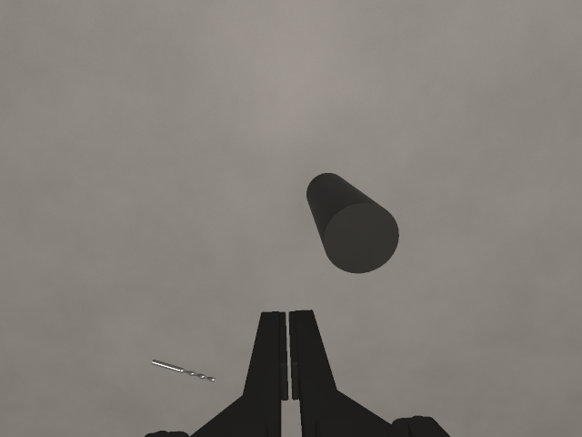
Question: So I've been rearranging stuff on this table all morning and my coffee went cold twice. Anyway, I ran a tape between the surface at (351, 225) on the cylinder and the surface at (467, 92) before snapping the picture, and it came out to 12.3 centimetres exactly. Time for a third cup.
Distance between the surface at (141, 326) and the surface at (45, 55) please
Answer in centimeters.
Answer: 17.3

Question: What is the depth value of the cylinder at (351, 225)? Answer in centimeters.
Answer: 8.8

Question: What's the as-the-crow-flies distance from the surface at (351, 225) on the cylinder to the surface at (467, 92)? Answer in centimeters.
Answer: 12.3

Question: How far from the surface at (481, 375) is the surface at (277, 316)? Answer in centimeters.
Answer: 22.7

